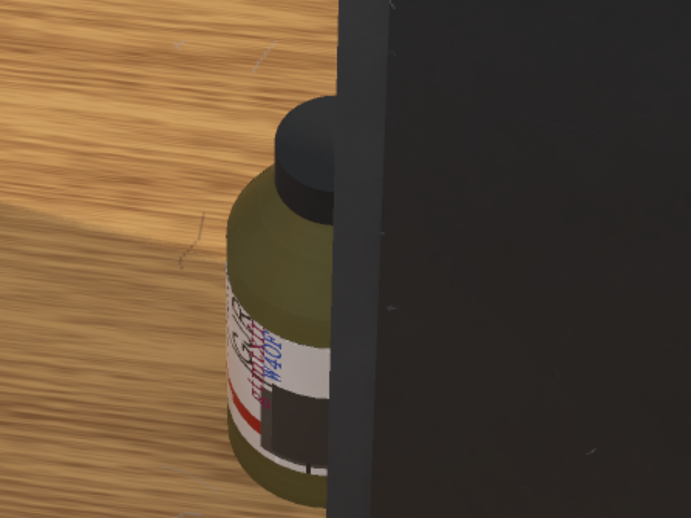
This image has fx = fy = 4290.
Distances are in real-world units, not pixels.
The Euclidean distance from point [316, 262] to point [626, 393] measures 223 mm.
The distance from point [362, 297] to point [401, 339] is 14 mm.
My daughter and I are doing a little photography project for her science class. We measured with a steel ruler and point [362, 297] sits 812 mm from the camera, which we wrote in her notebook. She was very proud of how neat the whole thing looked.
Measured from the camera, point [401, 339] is 820 mm away.
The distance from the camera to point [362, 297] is 812 mm.
